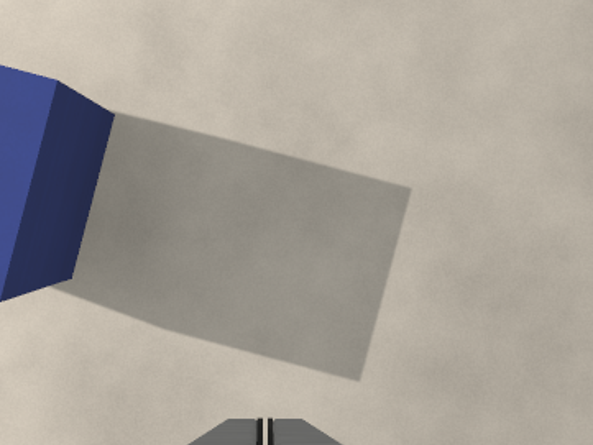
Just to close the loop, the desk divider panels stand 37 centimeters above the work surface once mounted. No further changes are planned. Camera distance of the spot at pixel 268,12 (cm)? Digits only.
21.6

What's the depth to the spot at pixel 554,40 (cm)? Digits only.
22

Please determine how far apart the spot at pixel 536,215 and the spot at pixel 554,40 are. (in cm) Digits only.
5.9

